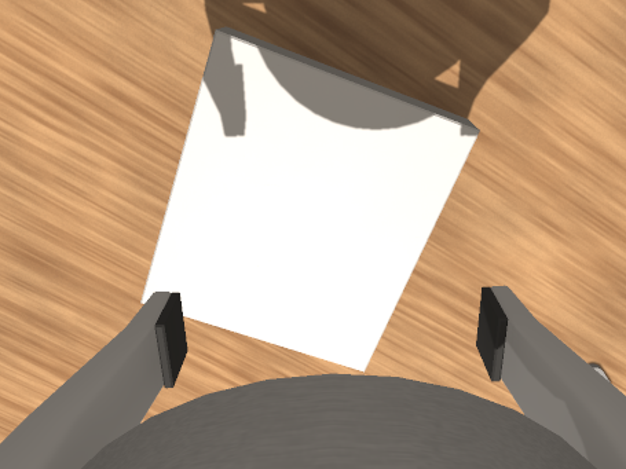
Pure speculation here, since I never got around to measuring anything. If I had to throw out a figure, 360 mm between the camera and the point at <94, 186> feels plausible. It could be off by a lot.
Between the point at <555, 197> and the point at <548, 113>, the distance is 39 mm.
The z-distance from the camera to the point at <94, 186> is 249 mm.
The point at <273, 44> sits 219 mm from the camera.
